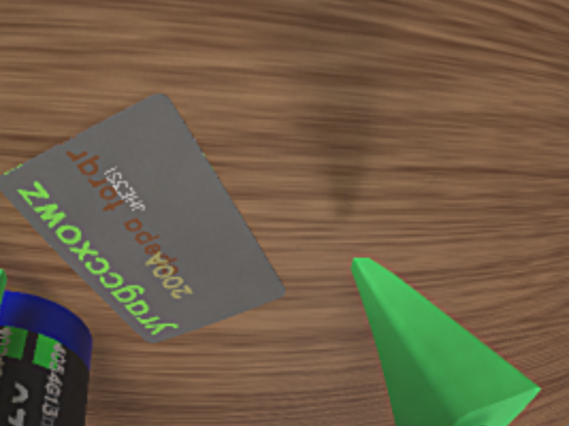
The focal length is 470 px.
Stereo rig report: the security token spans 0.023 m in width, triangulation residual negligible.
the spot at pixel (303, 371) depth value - 0.201 m
